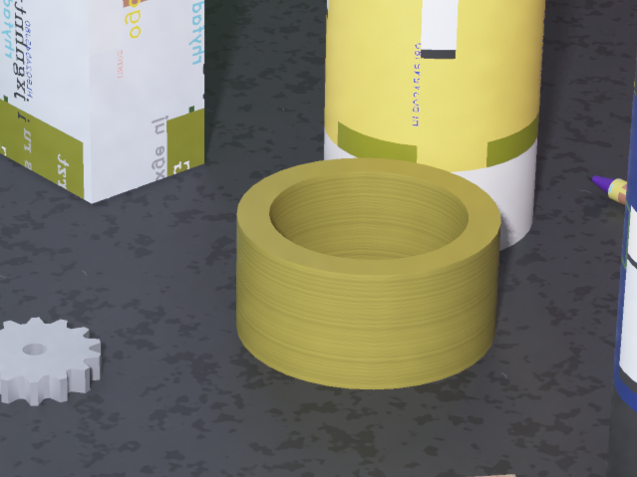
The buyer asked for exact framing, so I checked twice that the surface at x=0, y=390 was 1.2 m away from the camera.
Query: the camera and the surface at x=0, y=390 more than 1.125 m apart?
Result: yes
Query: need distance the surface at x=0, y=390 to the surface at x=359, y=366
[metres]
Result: 0.152 m
